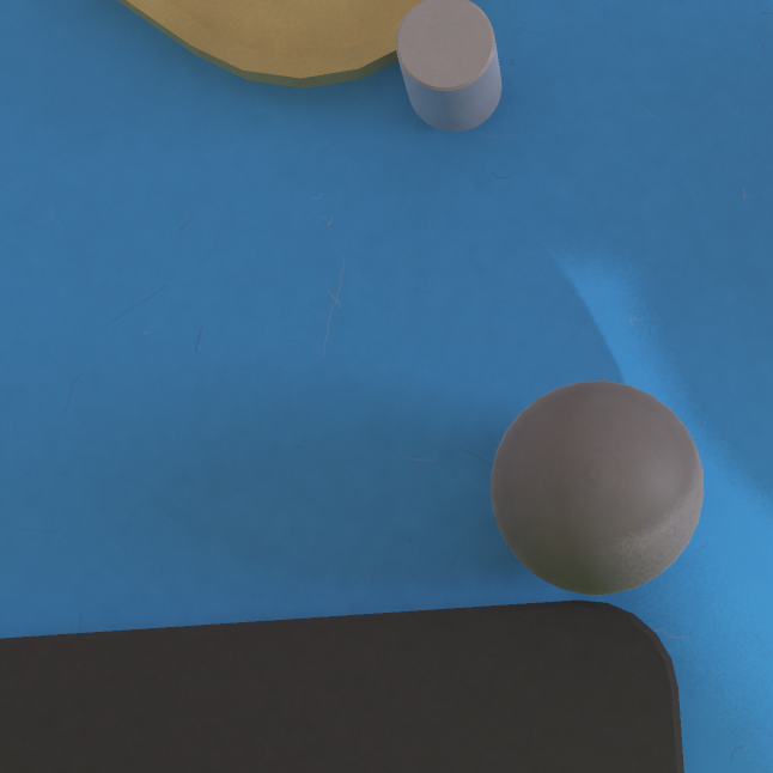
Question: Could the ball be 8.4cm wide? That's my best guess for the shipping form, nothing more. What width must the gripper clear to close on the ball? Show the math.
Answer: Depth ≈ 74.9 cm
Opposite edges: (491, 487), (702, 487)
Span in the image = 702 - 491 = 211 px
Focal length ≈ 2870 px
True span = depth · span in the image / focal length = 74.9 · 211 / 2870 = 5.5 cm
